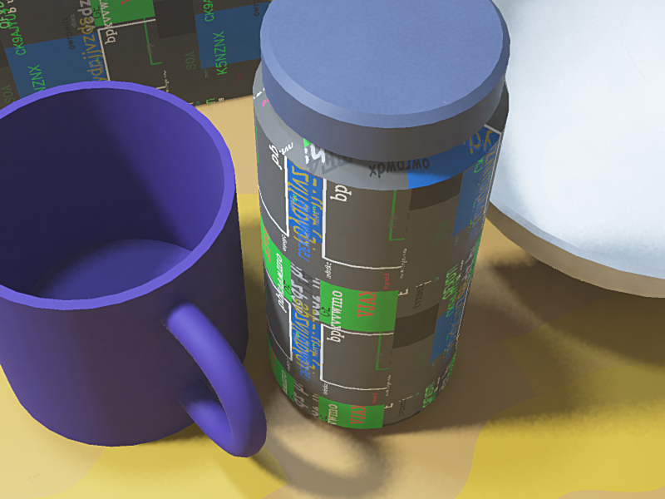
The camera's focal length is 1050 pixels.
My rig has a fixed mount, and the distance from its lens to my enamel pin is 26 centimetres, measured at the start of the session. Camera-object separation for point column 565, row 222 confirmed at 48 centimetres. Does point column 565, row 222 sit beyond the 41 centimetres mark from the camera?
Yes.
